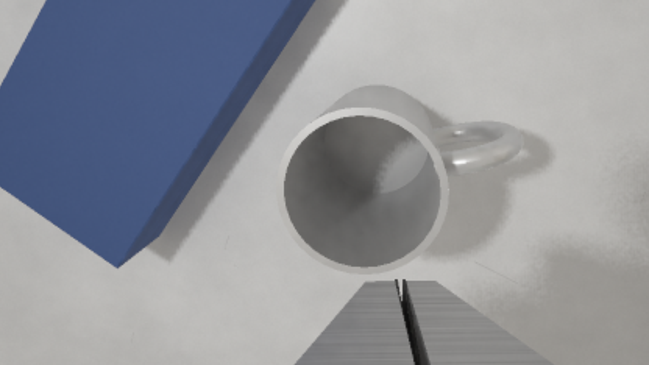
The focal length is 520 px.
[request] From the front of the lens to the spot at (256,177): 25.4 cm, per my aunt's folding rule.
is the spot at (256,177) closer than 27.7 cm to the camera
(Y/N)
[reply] Y
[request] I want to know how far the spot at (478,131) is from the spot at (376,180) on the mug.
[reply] 5.6 cm
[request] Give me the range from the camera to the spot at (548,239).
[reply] 24 cm
